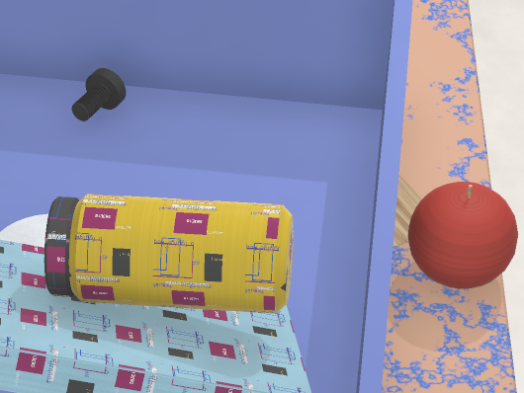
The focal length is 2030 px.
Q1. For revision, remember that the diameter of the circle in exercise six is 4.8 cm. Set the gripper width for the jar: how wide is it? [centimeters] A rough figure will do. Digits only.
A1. 6

